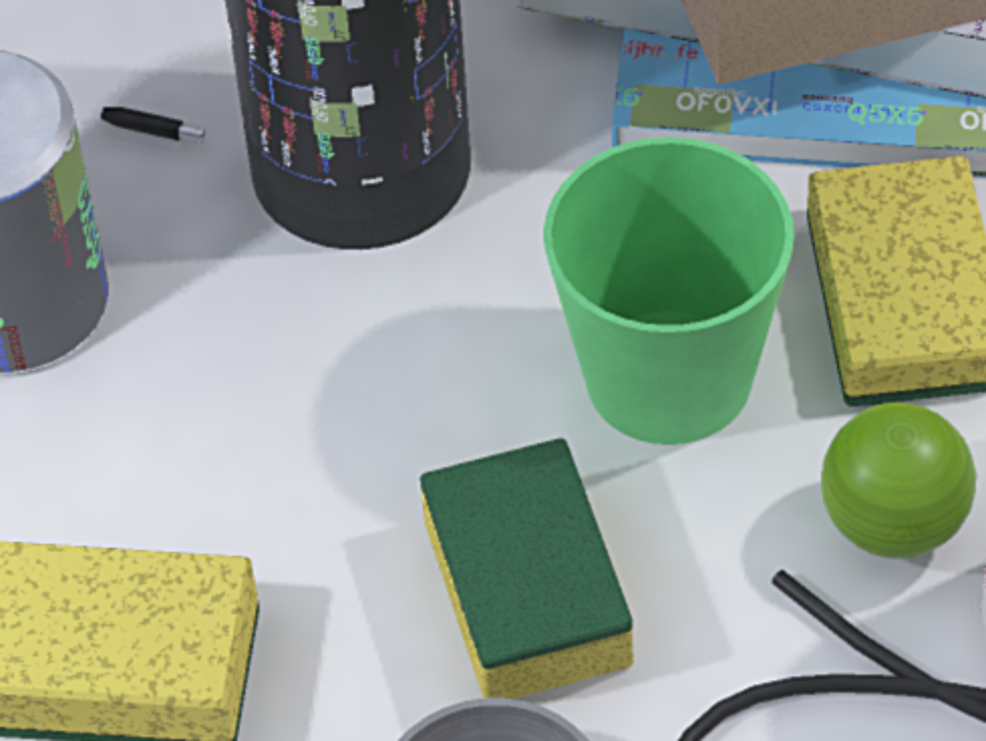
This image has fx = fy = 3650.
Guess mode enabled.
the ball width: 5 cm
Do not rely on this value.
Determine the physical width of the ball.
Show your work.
Depth ≈ 131.6 cm
Edge pixels: (822, 481), (974, 481)
Size in pixels = 974 - 822 = 152 px
Physical size = depth × size in pixels / focal length = 131.6 × 152 / 3650 = 5.5 cm
